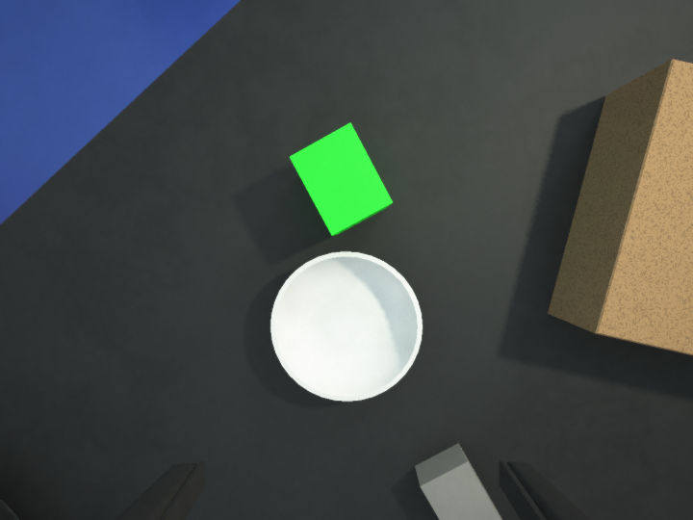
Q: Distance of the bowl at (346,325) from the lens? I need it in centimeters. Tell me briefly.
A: The range from the camera to the bowl at (346,325) is 25.9 centimetres.
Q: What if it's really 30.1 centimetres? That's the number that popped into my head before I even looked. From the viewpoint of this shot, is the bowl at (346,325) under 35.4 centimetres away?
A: Yep.
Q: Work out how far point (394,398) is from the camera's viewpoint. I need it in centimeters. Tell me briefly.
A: The range from the camera to point (394,398) is 26.6 centimetres.
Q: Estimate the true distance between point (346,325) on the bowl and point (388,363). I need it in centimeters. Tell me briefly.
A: The direct distance between point (346,325) on the bowl and point (388,363) works out to 3.7 centimetres.
